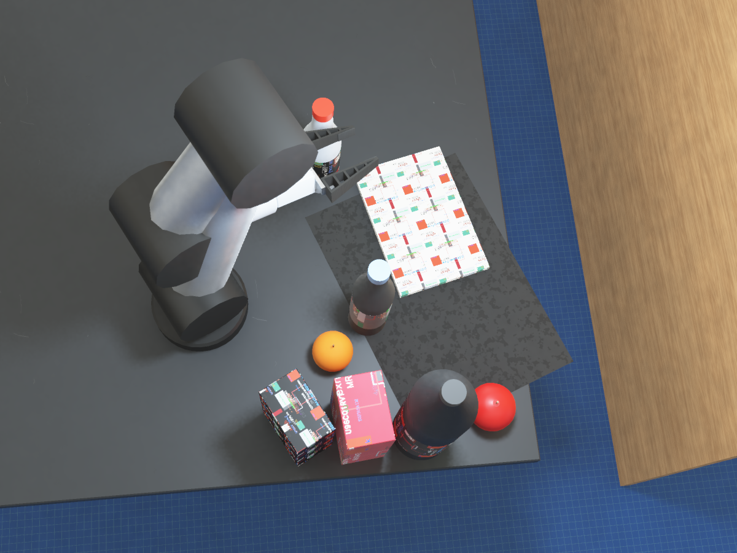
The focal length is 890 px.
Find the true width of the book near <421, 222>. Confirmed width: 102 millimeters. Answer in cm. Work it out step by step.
Physical size = 10.2 cm (from the question)
No estimate is needed, so the answer is 10.2 cm.
